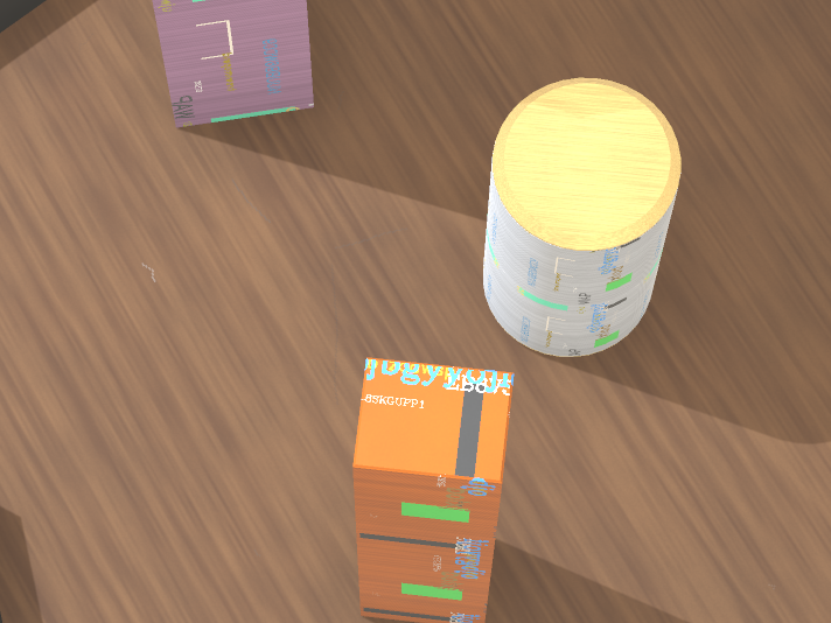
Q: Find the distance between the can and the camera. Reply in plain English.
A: Maybe 97 centimetres.
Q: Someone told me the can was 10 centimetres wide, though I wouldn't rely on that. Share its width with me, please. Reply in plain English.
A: The can: about 6 centimetres.
